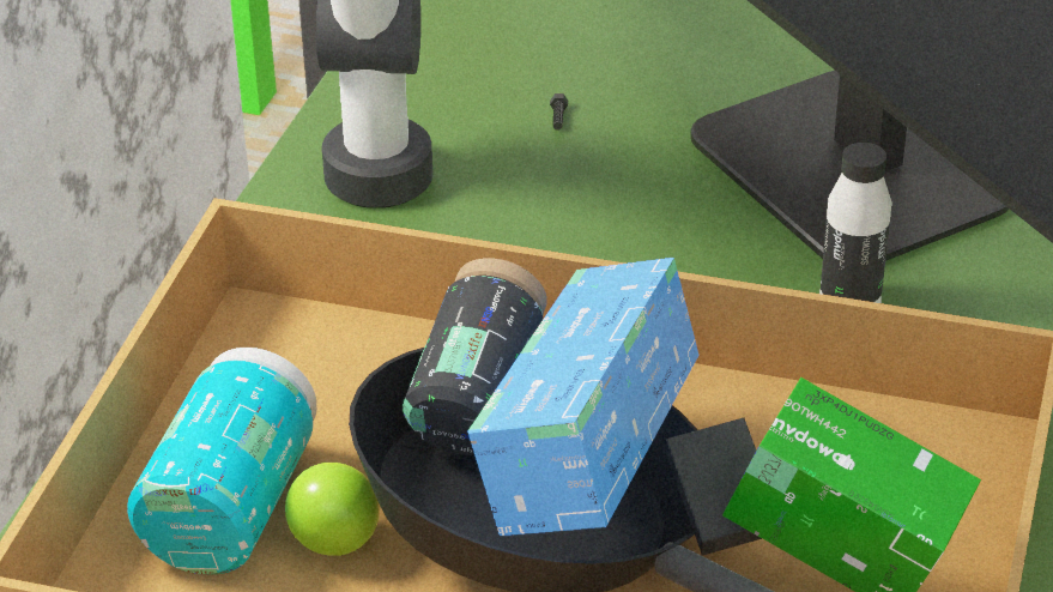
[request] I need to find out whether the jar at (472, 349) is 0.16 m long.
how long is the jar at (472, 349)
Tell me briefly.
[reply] It's 0.13 m long.
